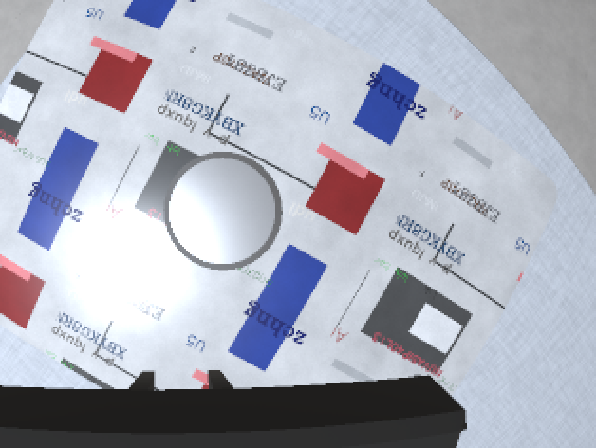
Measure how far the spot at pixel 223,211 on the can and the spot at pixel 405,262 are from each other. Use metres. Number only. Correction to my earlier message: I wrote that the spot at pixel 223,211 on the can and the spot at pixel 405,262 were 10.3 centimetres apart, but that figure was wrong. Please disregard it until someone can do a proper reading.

0.192

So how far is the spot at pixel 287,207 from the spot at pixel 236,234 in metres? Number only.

0.128

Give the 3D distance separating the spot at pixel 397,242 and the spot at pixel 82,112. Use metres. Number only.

0.287

